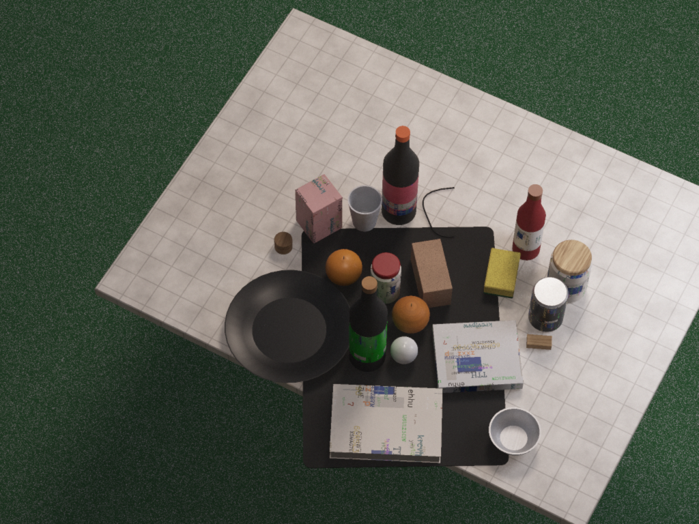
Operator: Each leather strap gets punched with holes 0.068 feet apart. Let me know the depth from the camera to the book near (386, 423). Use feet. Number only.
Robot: 12.8
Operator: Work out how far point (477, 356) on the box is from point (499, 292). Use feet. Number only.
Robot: 0.5
